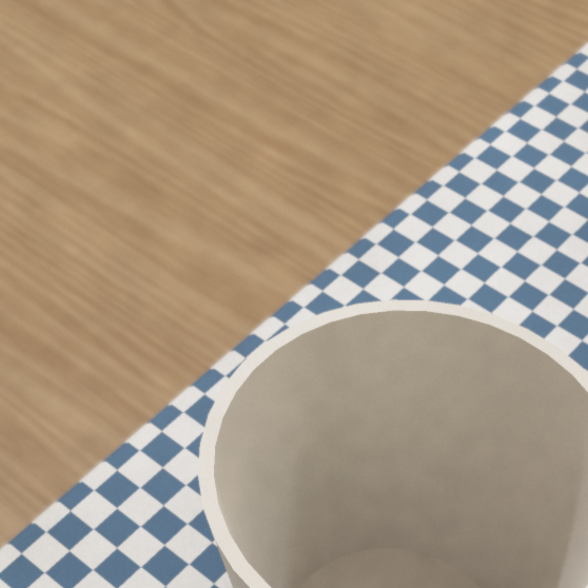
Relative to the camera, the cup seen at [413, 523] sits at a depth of 34.4 centimeters.
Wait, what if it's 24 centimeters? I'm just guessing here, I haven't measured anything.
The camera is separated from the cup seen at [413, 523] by 34.4 centimeters.
